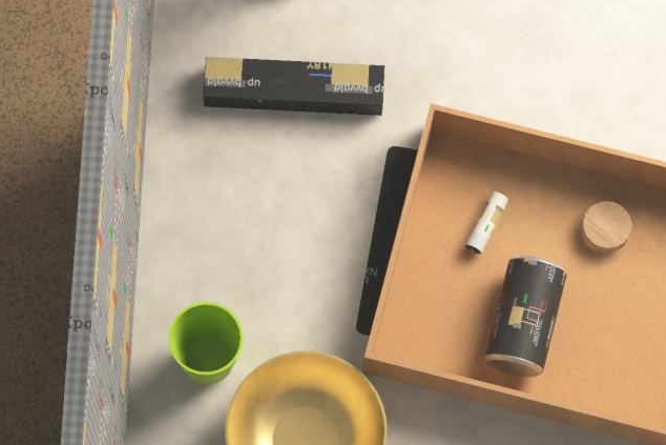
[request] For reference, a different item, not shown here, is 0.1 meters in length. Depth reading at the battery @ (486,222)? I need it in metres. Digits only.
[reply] 2.96
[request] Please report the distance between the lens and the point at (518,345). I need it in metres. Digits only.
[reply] 2.87
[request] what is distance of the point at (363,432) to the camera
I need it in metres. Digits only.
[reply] 2.89
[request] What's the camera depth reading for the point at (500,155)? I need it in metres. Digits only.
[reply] 3
